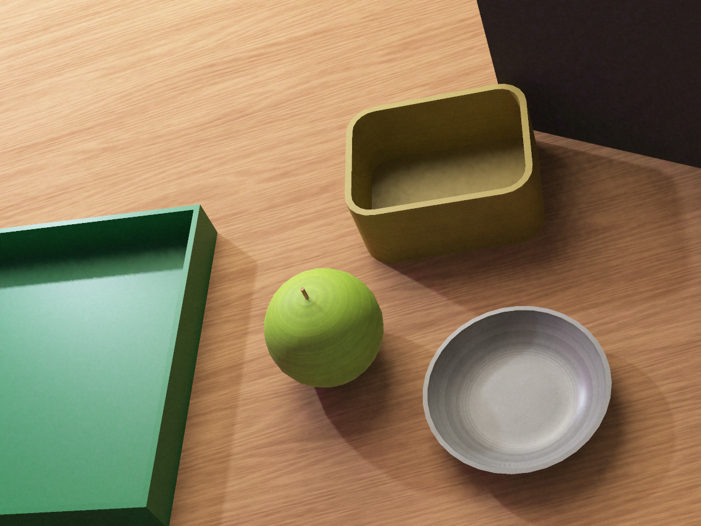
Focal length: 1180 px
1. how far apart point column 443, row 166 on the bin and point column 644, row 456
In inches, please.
10 inches
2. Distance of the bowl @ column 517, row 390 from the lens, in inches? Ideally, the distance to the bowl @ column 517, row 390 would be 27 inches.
29 inches
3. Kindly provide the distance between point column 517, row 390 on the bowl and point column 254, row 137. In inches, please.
12 inches
